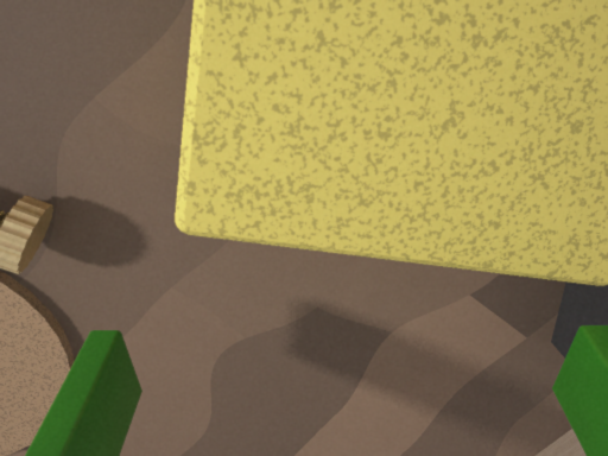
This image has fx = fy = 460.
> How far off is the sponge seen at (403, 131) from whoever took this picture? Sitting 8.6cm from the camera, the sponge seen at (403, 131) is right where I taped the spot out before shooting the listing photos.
8.6cm
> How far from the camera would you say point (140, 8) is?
Around 10.6cm
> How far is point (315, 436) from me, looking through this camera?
Around 17.9cm
